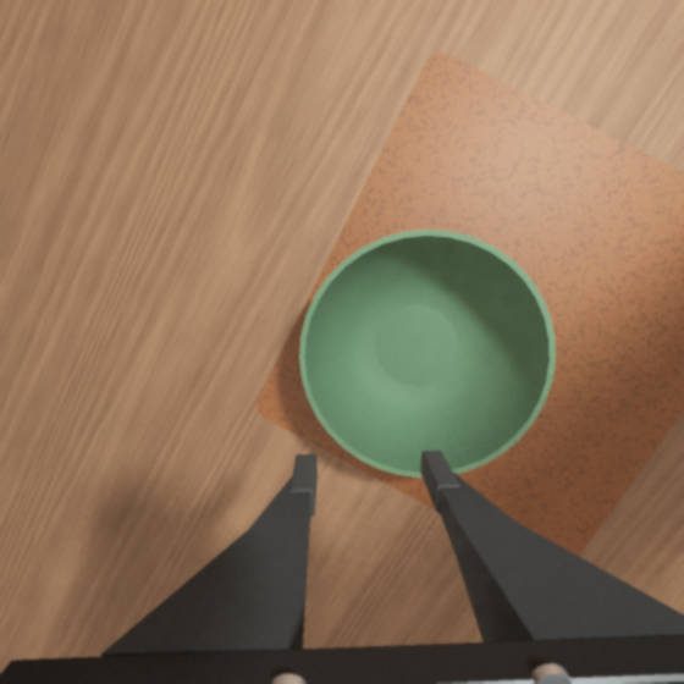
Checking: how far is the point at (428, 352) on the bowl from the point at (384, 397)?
4 cm or so.
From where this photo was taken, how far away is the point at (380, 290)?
It's about 24 cm away.
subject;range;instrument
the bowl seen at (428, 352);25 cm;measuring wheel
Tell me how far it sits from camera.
From what you told me, 25 cm.
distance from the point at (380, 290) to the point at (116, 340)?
19 cm
